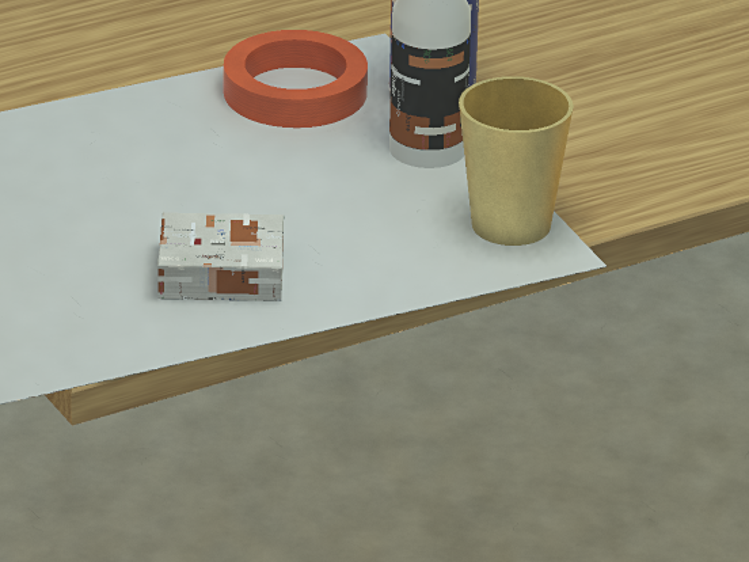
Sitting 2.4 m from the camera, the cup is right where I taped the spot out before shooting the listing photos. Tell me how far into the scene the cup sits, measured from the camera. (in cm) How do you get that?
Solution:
Depth = 240.0 cm, as given
There's nothing to calculate: the depth is 240.0 cm.
